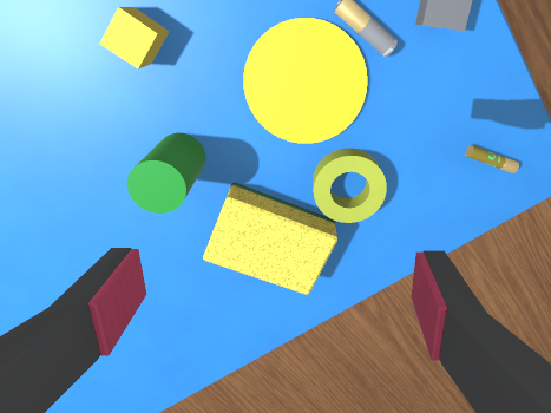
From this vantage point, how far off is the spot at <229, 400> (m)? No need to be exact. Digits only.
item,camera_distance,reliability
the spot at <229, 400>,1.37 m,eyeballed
1.8
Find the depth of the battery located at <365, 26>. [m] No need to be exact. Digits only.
0.28
